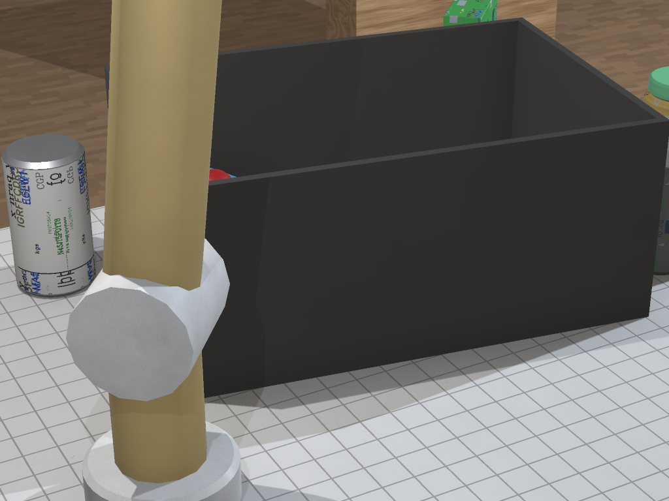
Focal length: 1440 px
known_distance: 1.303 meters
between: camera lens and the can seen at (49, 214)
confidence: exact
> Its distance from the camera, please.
1.303 meters
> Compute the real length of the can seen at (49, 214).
~0.151 meters
